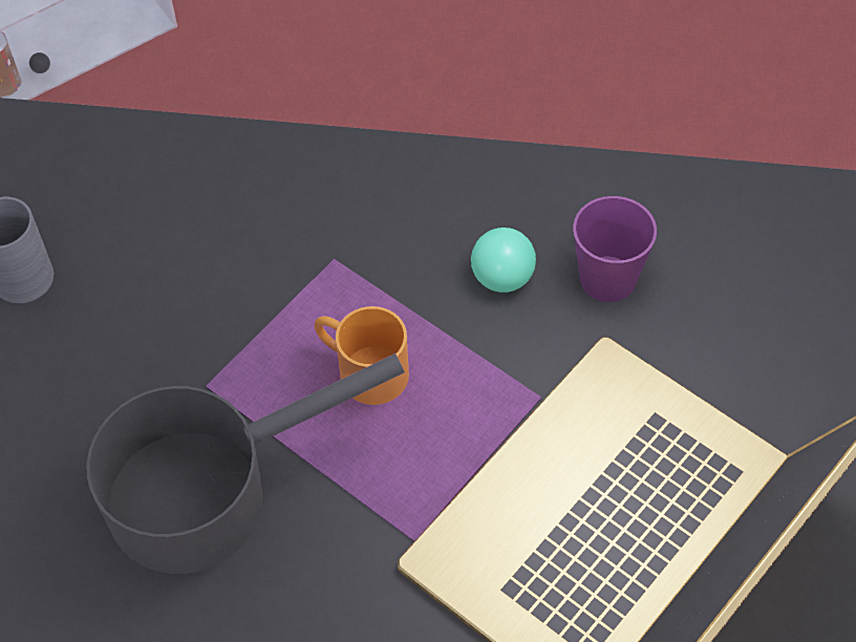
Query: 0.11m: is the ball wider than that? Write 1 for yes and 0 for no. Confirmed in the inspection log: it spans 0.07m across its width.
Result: 0
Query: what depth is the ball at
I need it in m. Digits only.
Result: 1.7
